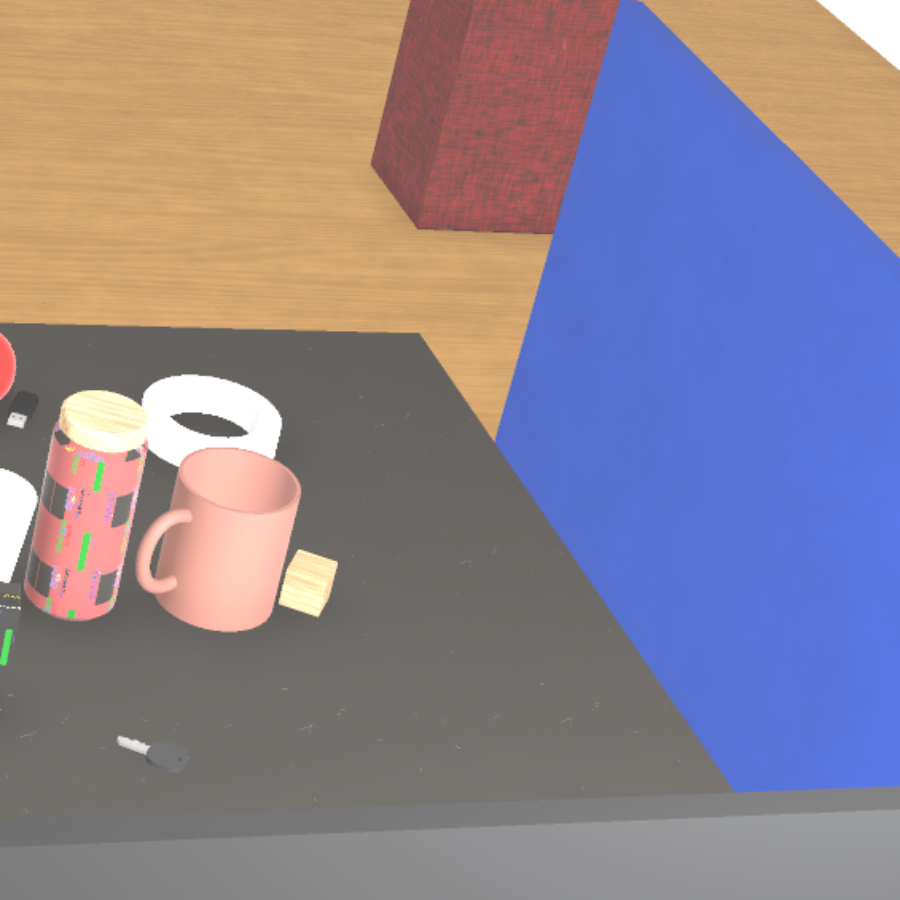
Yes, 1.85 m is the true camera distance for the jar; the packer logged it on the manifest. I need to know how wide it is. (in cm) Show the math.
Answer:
Depth = 185.0 cm, as given
Edge pixels: (41, 496), (133, 515)
Span in pixels = sqrt((133 - 41)^2 + (515 - 496)^2) = 94 px
Focal length: about 2780 px
True span = depth * span in pixels / focal length = 185.0 * 94 / 2780 = 6.3 cm
